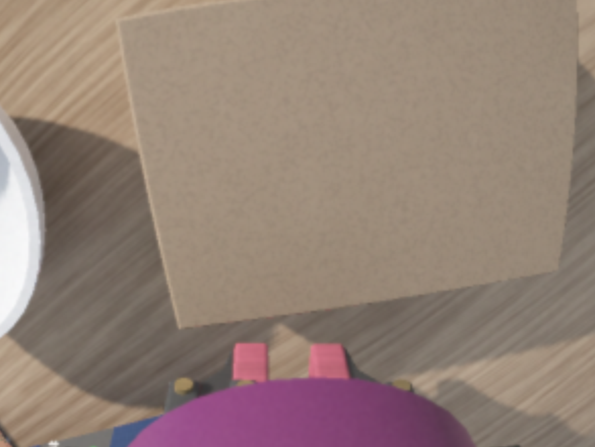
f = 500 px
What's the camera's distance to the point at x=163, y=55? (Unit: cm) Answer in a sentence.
Along the camera's viewing axis, the point at x=163, y=55 is 9.5 centimeters out.
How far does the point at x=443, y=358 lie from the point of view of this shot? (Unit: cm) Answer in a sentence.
Seen from the camera, the point at x=443, y=358 lies at a depth of 18.1 centimeters.
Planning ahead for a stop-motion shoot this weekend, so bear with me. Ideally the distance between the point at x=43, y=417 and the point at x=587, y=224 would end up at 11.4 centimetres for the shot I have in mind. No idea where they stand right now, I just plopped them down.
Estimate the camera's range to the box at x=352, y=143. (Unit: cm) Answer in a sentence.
Measured from the camera, the box at x=352, y=143 is 10.8 centimeters away.
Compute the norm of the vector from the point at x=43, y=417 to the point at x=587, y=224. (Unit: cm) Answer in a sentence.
The direct distance between the point at x=43, y=417 and the point at x=587, y=224 works out to 22.4 centimeters.
